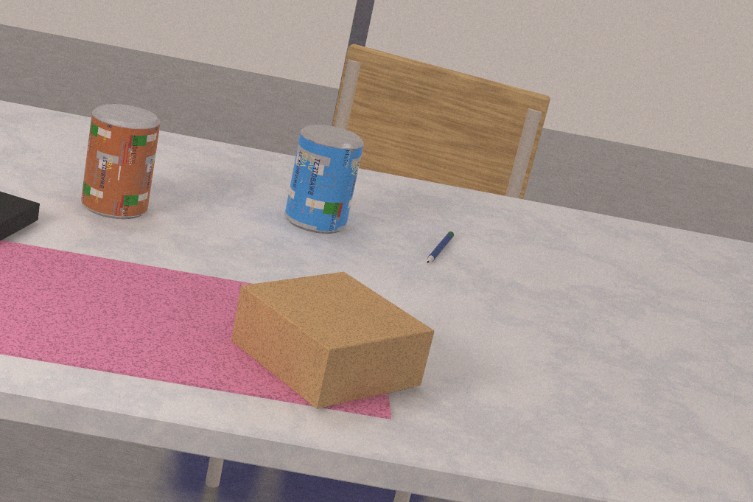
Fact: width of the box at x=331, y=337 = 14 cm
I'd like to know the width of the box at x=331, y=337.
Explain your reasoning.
Real span ≈ 14.0 cm (your figure)
So the width is 14.0 cm.
